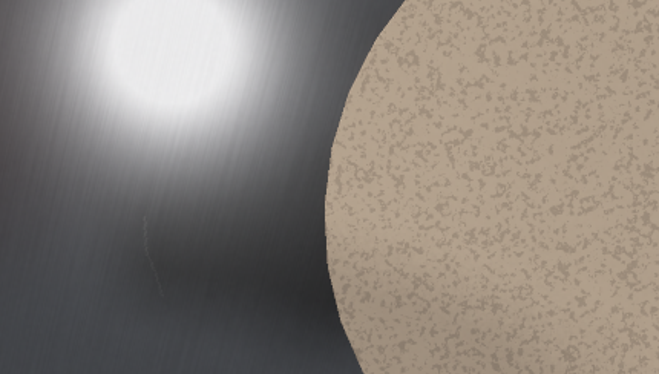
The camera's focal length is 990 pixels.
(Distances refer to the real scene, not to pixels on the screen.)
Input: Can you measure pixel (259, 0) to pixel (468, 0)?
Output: 1.1 inches.
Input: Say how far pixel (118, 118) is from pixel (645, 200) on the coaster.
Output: 2.9 inches.
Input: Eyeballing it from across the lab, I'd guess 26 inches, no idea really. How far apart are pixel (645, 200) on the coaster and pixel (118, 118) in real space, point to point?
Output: 2.9 inches.
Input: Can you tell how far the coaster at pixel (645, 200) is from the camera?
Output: 5.5 inches.
